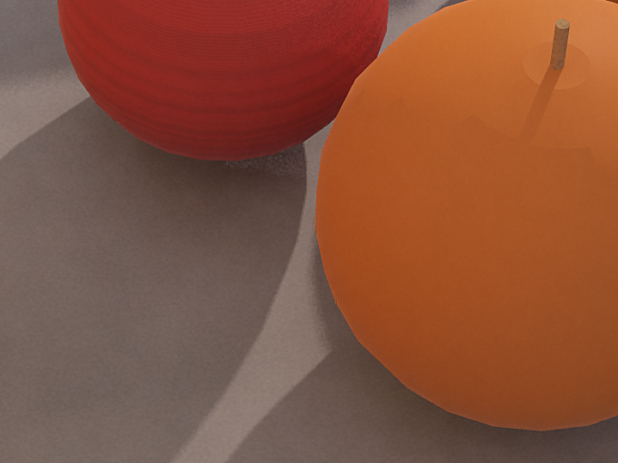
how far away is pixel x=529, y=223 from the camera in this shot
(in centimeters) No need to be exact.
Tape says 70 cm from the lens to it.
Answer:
It's 70 cm.
